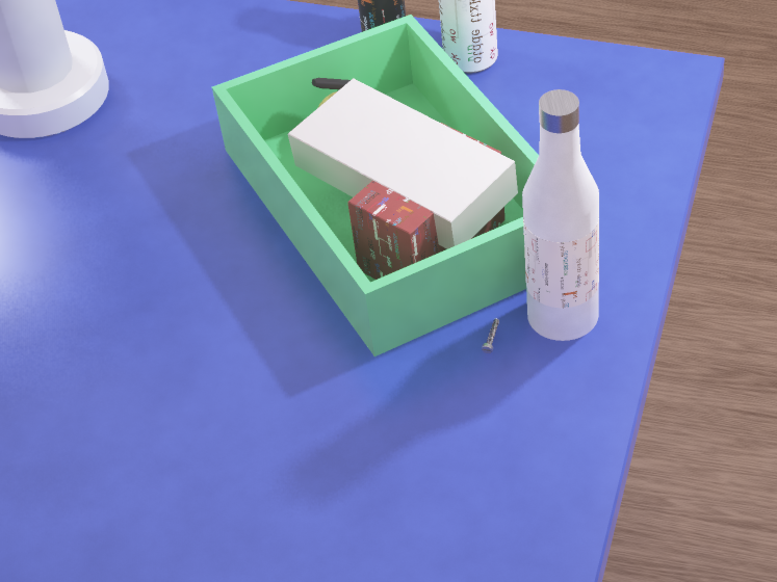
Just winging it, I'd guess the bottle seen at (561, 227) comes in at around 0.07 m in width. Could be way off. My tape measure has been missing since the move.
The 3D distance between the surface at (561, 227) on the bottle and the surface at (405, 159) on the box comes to 0.19 m.
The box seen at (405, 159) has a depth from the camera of 1.38 m.
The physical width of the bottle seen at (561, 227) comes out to 0.06 m.
